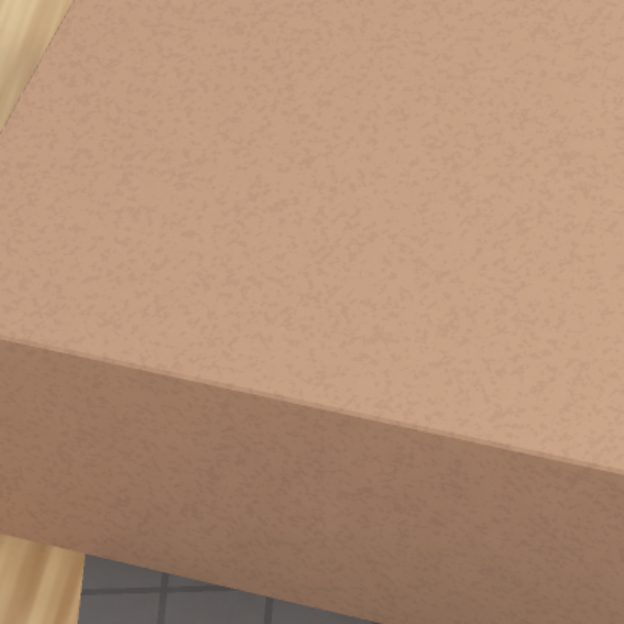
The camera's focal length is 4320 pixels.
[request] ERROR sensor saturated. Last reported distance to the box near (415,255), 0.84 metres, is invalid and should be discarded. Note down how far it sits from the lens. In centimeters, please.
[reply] 101.9
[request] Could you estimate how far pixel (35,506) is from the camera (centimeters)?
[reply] 107
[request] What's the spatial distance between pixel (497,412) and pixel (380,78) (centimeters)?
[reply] 11.1
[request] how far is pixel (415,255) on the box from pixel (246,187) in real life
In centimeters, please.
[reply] 4.8
